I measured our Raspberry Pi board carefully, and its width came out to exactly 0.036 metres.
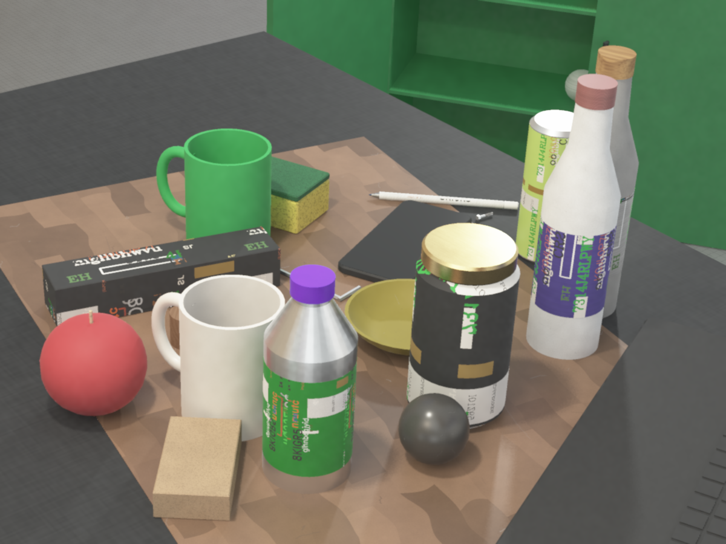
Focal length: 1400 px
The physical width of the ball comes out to 0.051 metres.
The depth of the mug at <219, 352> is 0.988 metres.
